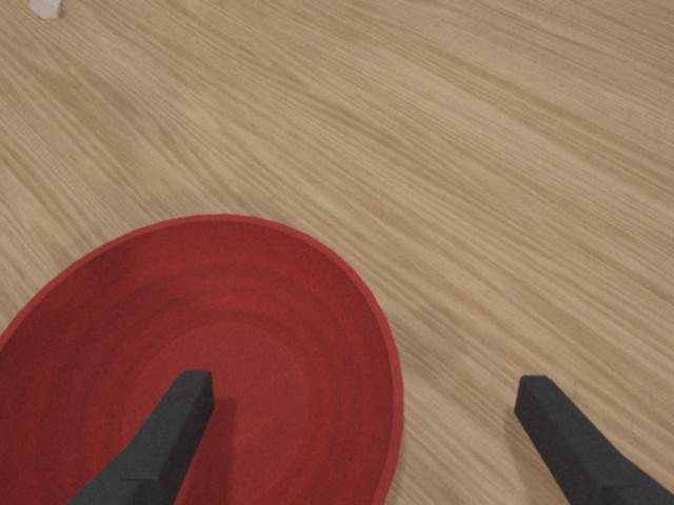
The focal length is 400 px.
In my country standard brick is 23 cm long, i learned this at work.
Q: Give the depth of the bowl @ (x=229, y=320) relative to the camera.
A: Approximately 16.1 cm.
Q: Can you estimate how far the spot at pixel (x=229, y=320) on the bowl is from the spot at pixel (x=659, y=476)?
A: Roughly 16.6 cm.
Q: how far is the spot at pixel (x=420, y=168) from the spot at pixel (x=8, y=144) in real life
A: Estimated: 22.2 cm.
